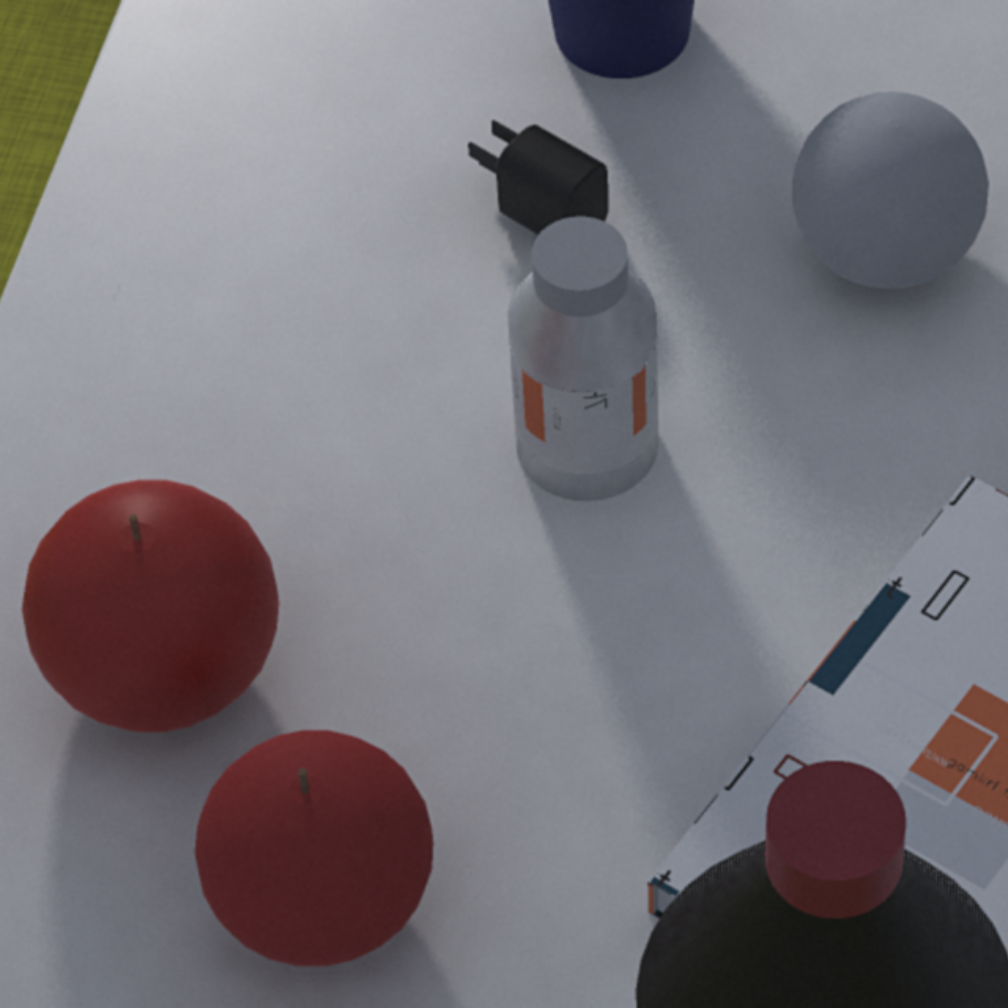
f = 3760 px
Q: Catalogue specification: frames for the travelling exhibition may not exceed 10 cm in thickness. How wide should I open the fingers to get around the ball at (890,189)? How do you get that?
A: Distance from the camera ≈ 125.8 cm
Opposite edges: (793, 189), (988, 189)
Size in the image = 988 - 793 = 195 px
True size = distance from the camera * size in the image / focal length = 125.8 * 195 / 3760 = 6.5 cm
